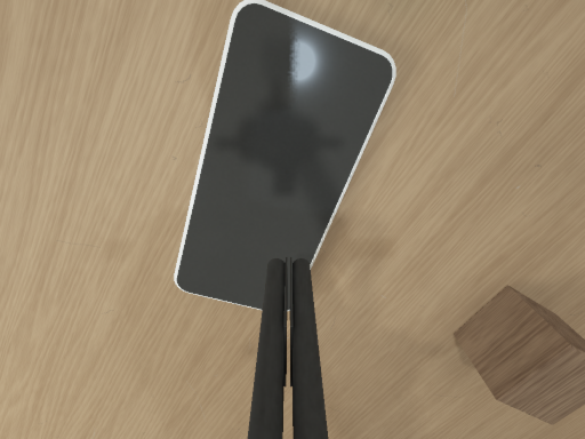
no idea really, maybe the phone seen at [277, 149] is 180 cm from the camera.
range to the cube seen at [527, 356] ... 16.8 cm
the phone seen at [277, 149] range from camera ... 14.5 cm
